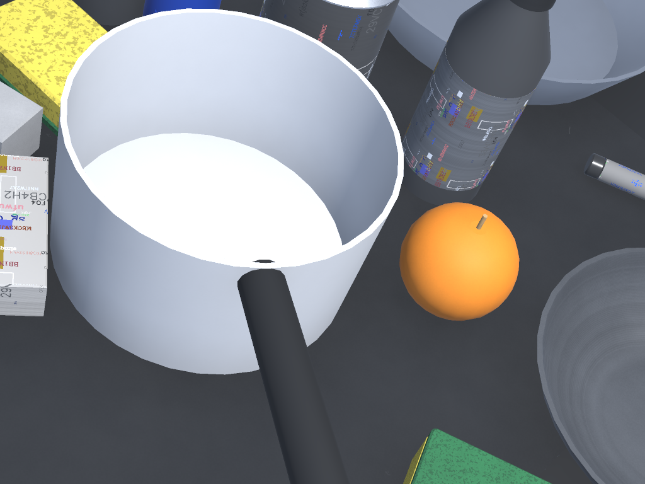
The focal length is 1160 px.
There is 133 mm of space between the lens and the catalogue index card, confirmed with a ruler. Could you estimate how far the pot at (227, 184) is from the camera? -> 663 mm
